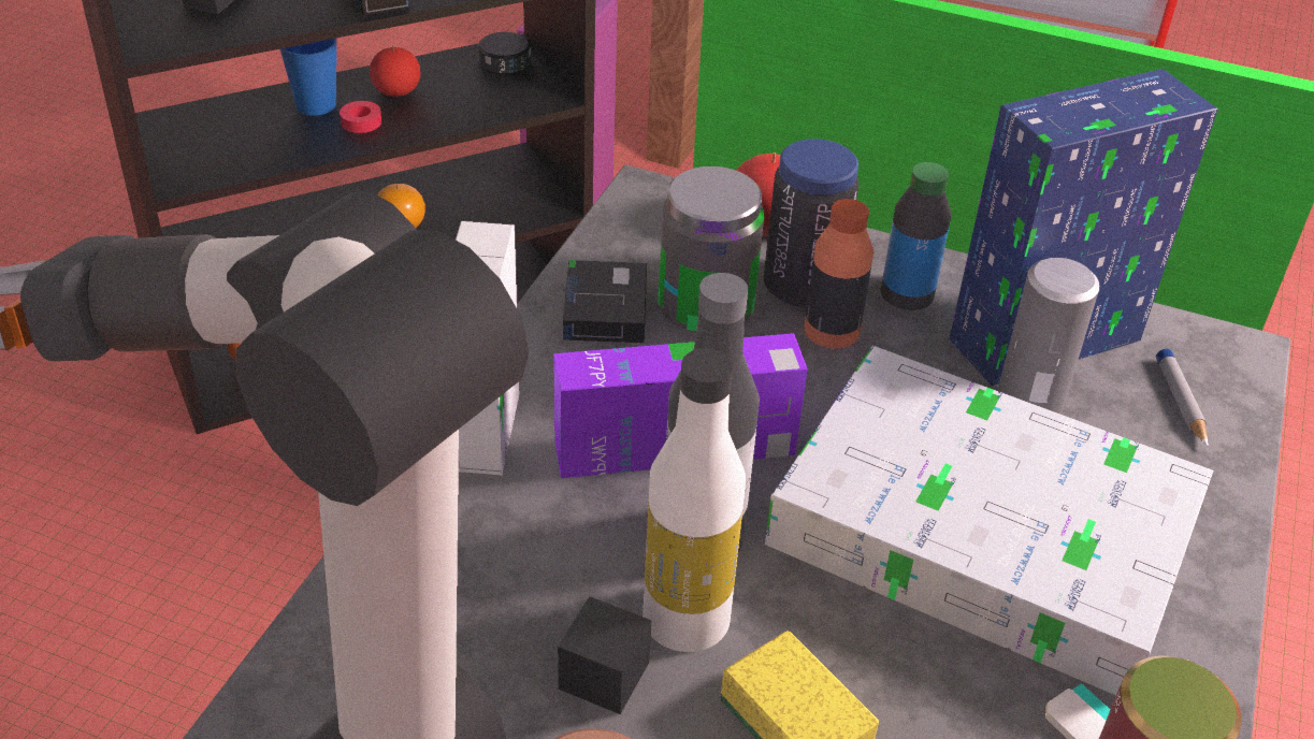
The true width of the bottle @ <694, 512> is 2 inches.
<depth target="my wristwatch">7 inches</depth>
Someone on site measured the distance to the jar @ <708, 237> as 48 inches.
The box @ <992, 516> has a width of 11 inches.
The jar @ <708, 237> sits 48 inches from the camera.
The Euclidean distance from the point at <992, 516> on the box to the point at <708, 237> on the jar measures 13 inches.
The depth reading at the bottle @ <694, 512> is 37 inches.
